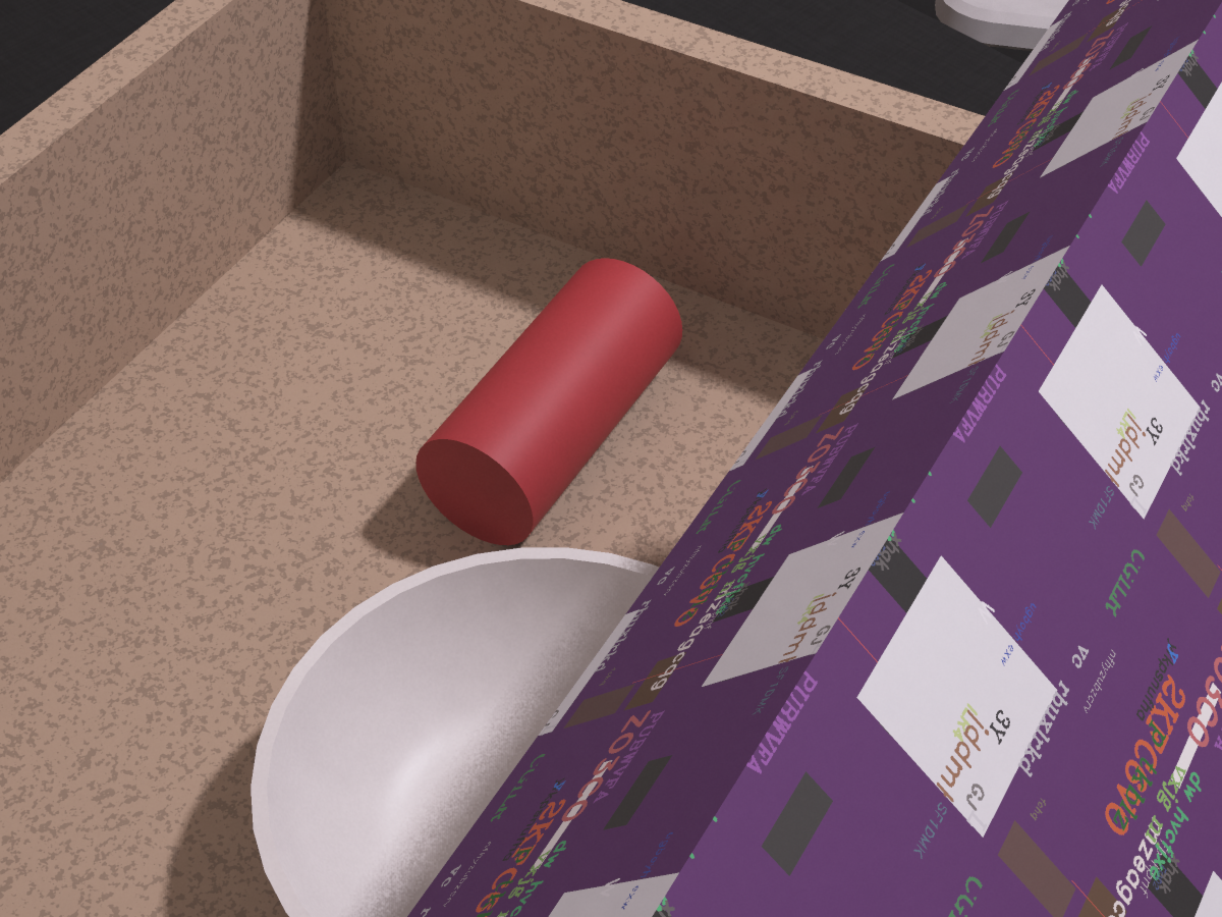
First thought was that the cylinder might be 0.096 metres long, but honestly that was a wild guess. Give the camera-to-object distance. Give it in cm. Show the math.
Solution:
Physical size ≈ 7.6 cm
Edge pixels: (449, 520), (657, 282)
Size in the image = √((657 - 449)² + (520 - 282)²) = 316 px
Focal length ≈ 1880 px
Depth = focal length · physical size / size in the image = 1880 · 7.6 / 316 = 45.2 cm
